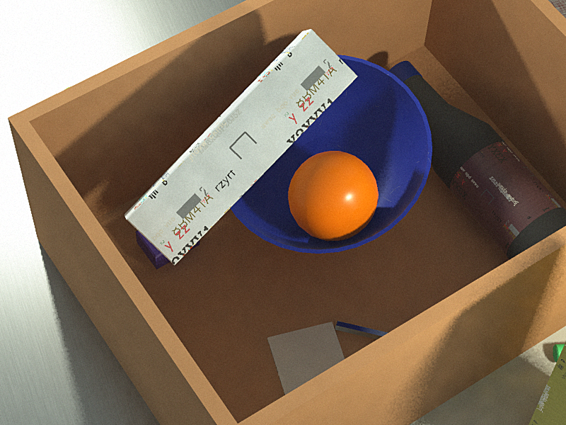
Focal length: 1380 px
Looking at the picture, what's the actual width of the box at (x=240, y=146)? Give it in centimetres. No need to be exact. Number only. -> 5
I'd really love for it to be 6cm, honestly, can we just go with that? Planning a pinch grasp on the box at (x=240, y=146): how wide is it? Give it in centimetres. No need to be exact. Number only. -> 5
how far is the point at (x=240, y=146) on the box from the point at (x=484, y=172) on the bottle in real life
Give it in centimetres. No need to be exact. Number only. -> 23
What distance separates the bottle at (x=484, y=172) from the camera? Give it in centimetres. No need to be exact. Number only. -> 111
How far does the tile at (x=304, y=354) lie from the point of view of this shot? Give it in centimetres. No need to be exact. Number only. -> 108
